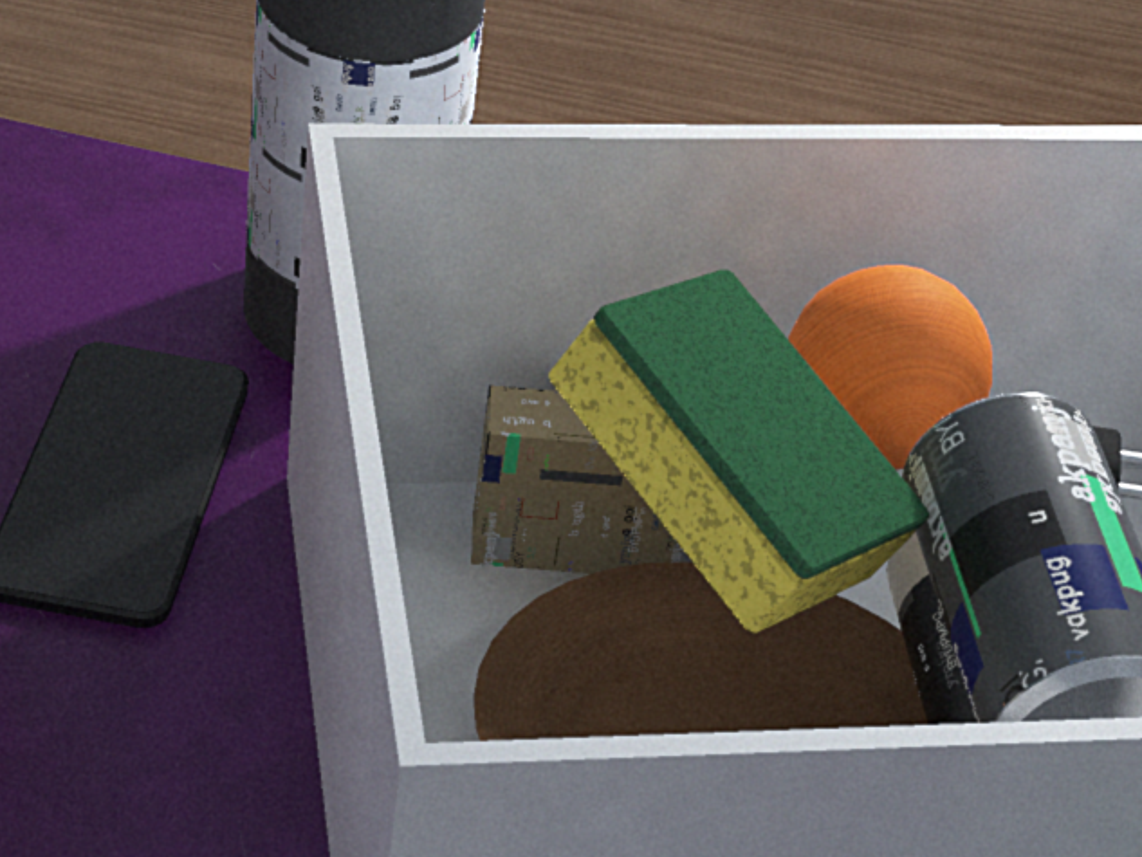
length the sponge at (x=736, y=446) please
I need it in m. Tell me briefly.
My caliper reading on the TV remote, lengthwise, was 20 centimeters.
About 0.117 meters, I think.
